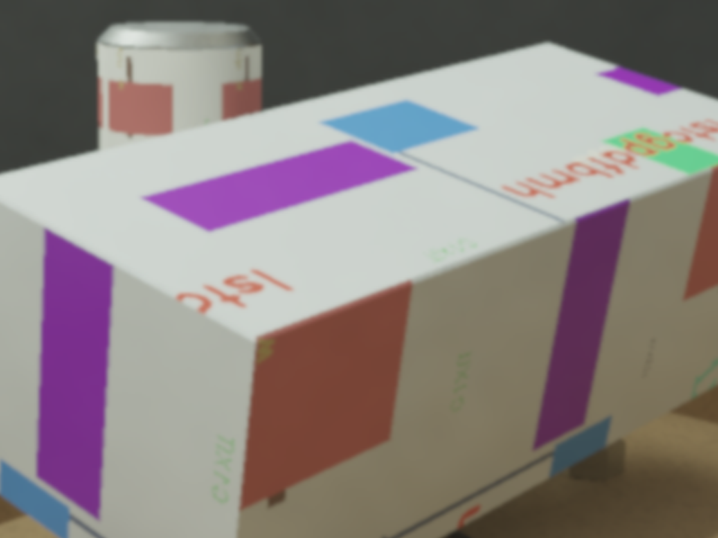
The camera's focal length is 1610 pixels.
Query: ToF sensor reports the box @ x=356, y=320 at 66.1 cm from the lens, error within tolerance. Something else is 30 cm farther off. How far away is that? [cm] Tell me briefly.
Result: Going by the figure you gave, it's 96.1 cm.
